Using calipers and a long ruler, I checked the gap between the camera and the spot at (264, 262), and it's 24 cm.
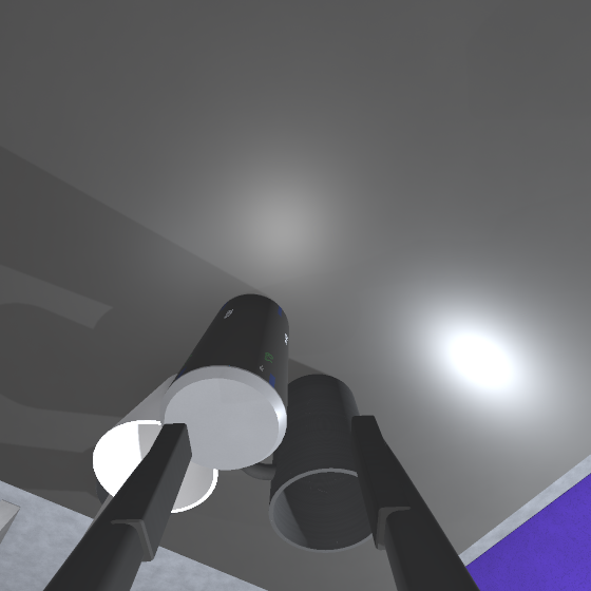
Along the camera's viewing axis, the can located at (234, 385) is 14 cm out.
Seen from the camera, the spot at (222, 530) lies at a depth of 34 cm.
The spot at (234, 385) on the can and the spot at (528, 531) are 175 cm apart.
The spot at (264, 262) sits 24 cm from the camera.
